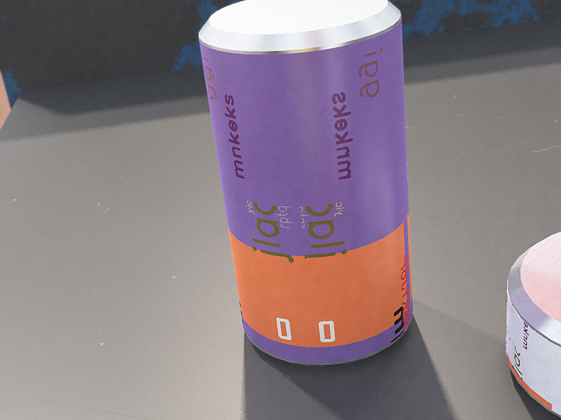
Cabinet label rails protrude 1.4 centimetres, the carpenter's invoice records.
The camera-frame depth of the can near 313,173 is 25.2 centimetres.
